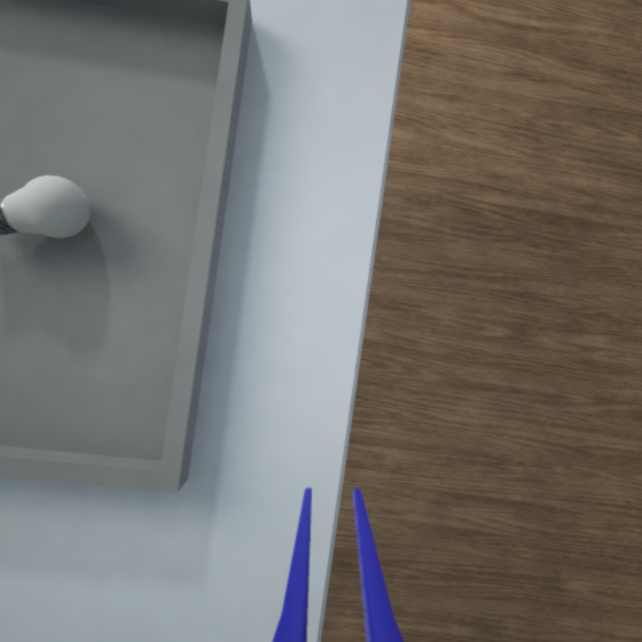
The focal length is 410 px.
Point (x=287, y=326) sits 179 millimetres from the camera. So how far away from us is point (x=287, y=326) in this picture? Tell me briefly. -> The depth is 179 millimetres.
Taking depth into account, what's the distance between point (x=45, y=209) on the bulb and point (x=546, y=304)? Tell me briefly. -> I get 880 millimetres.
